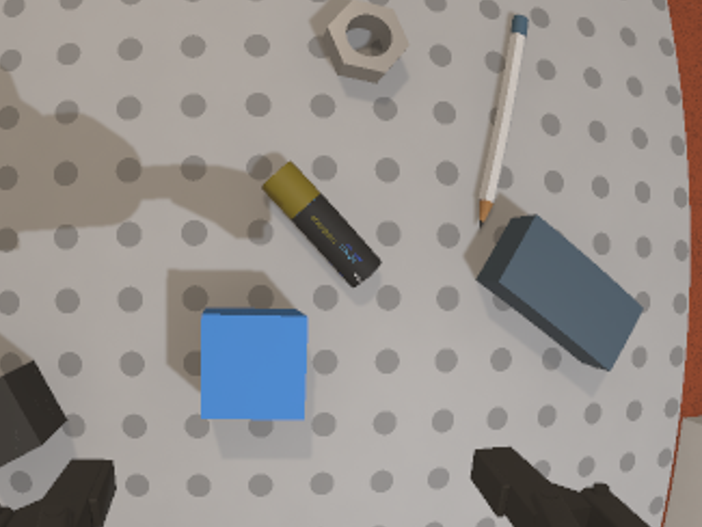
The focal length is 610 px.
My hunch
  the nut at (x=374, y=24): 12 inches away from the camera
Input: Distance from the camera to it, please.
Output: 12.6 inches
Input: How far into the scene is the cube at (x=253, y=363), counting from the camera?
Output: 10.5 inches
